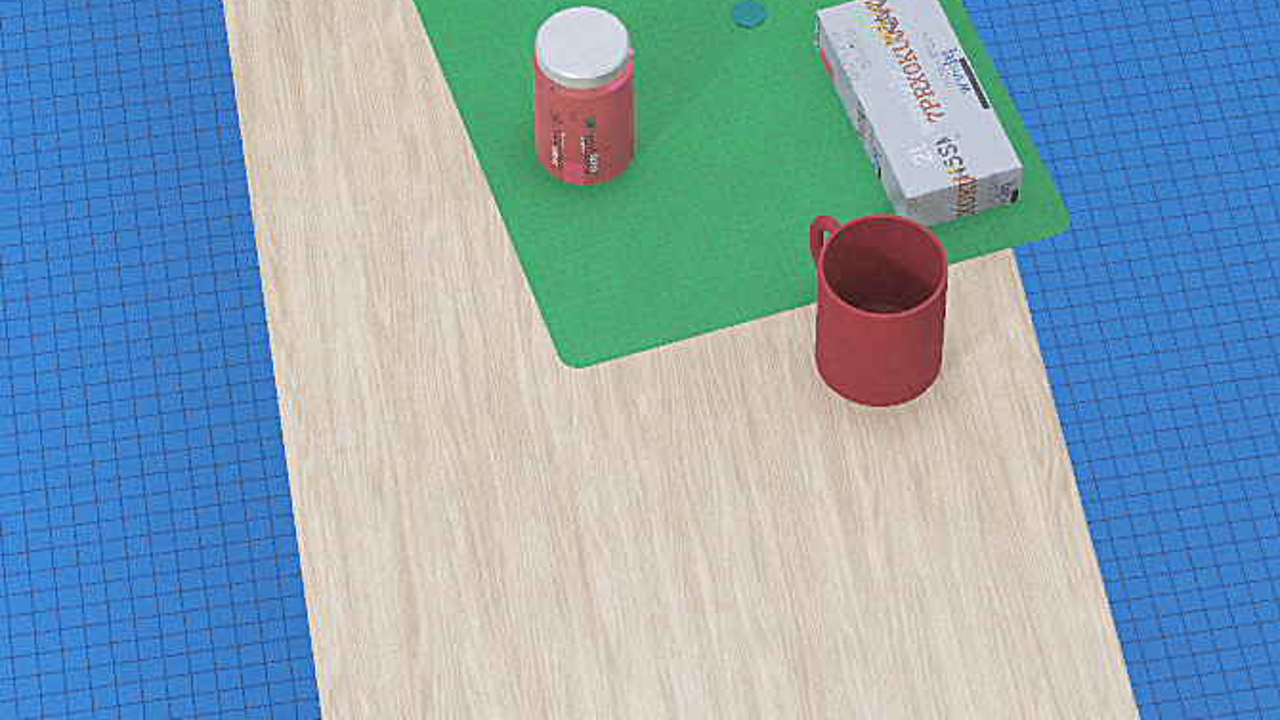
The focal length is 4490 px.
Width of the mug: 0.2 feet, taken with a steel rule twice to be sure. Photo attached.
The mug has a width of 0.2 feet.
